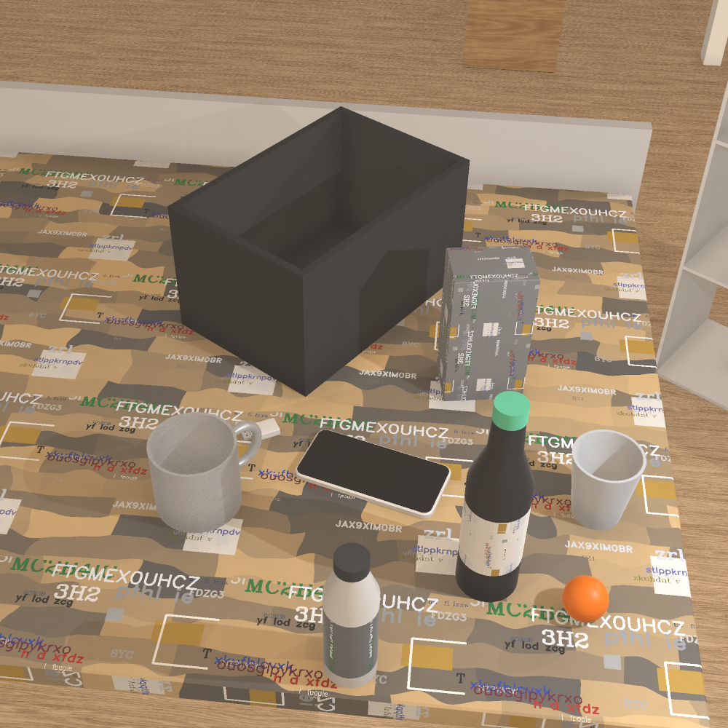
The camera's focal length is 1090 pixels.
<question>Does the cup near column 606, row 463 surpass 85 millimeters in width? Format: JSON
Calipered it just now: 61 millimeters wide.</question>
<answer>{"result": false}</answer>
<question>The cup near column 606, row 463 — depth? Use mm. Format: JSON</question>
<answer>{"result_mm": 1047}</answer>
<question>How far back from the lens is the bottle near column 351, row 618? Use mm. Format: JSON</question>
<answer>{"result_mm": 843}</answer>
